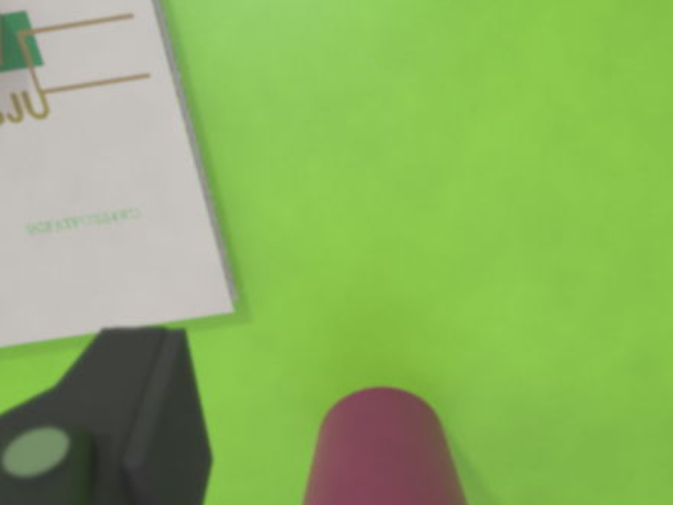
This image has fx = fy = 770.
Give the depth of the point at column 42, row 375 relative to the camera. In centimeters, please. 28
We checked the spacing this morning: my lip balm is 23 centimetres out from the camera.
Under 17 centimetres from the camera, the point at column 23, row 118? no
